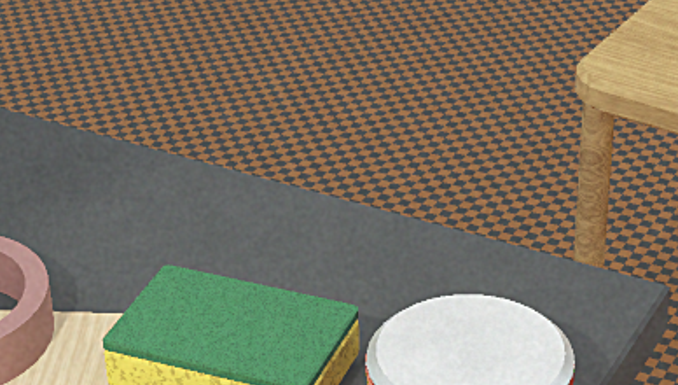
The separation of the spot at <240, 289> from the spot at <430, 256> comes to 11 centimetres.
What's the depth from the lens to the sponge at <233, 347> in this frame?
75.9 centimetres

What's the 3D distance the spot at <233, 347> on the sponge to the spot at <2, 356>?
10.2 centimetres

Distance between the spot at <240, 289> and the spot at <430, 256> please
11 centimetres

